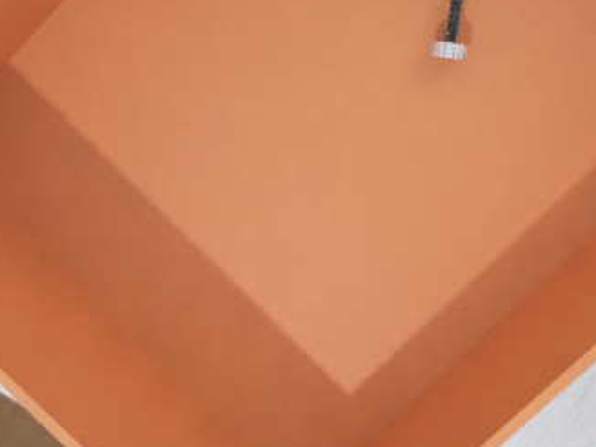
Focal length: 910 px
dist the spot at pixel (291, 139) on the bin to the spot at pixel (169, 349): 3.6 inches
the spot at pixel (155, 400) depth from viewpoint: 12.6 inches
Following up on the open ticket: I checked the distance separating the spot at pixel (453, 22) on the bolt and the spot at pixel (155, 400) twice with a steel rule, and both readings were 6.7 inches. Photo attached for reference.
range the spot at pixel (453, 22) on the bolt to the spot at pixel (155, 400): 6.7 inches
